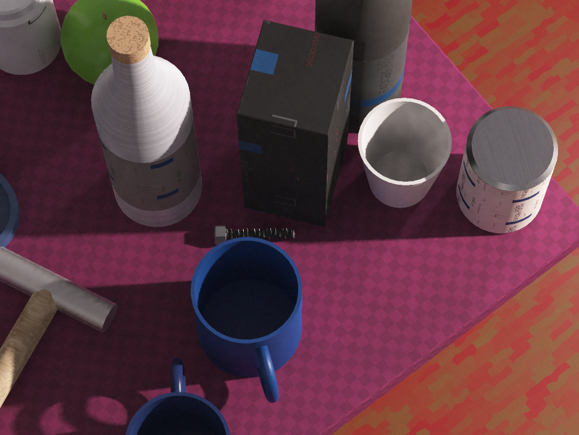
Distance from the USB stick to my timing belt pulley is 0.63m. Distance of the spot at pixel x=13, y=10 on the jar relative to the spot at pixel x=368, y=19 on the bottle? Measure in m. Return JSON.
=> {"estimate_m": 0.3}
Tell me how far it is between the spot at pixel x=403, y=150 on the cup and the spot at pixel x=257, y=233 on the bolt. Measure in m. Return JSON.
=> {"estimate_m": 0.15}
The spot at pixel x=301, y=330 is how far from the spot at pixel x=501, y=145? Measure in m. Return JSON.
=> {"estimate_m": 0.23}
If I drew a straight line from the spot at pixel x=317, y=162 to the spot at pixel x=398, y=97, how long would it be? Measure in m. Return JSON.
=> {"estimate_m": 0.18}
